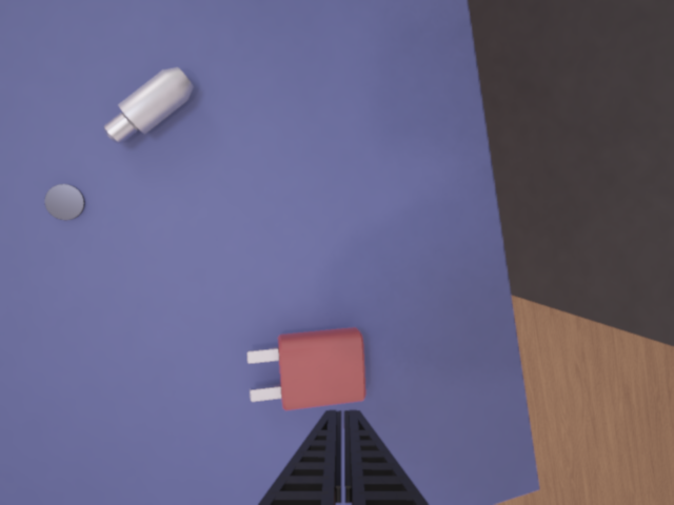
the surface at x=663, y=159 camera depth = 45.6 cm
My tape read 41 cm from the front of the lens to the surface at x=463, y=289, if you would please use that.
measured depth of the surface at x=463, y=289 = 41 cm
